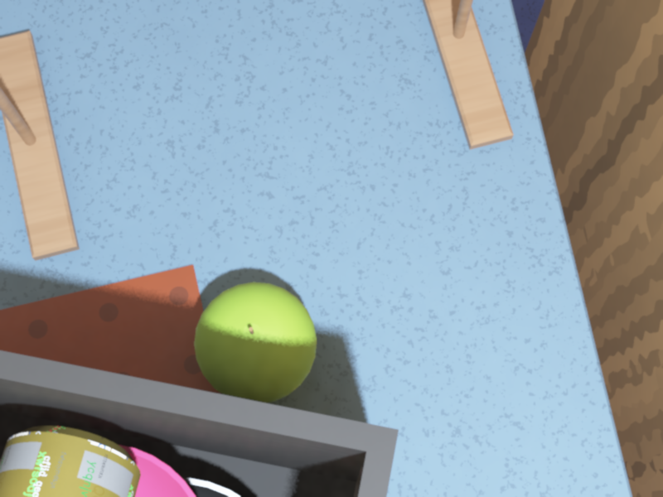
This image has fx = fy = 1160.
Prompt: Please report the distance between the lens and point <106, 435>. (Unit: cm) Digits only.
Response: 73.3

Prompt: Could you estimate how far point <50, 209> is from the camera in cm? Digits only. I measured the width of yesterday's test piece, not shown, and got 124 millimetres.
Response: 76.4

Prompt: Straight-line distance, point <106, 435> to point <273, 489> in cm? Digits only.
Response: 11.2

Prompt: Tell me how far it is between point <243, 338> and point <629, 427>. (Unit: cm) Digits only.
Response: 50.9

